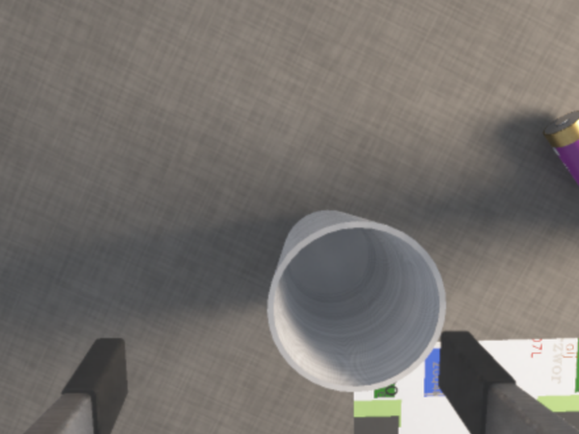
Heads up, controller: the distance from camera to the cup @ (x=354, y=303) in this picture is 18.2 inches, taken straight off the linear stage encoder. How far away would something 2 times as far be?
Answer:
36.4 inches
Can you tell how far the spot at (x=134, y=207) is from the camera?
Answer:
~18.5 inches
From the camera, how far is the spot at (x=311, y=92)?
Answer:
~18.1 inches
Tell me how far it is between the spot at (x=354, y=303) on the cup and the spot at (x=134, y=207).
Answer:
~8.7 inches
